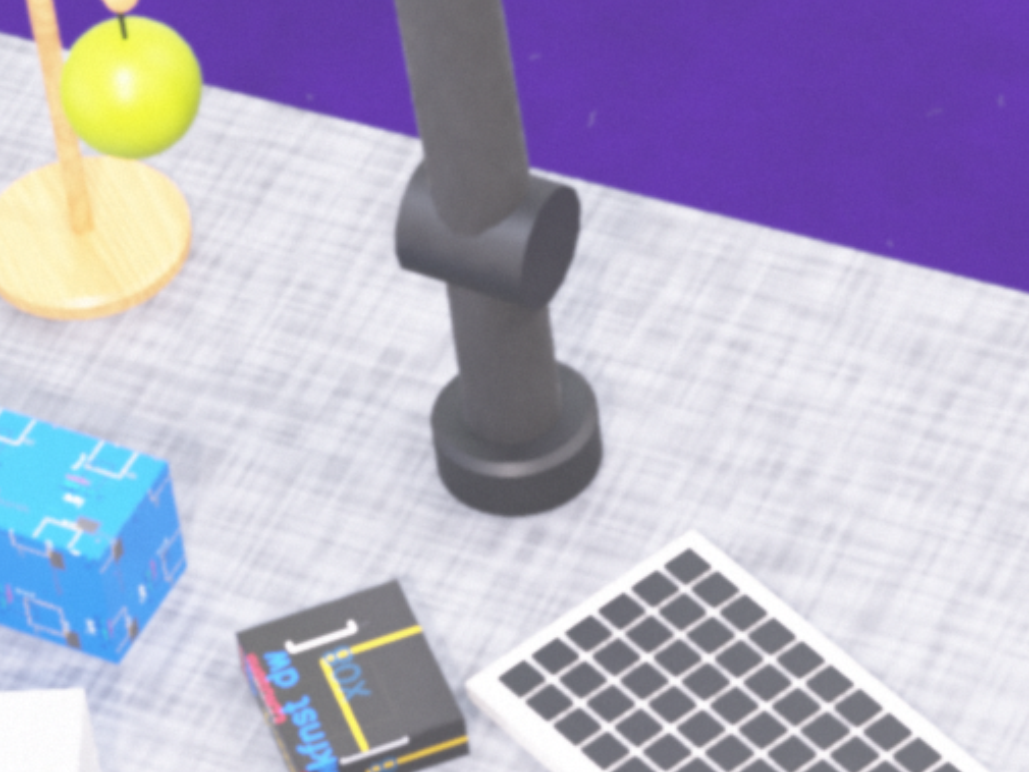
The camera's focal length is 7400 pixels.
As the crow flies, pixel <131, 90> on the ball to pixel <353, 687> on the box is 0.9 feet.
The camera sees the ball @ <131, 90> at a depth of 10.5 feet.
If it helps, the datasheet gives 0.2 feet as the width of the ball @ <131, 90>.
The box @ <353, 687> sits 10.6 feet from the camera.
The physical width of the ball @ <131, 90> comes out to 0.2 feet.
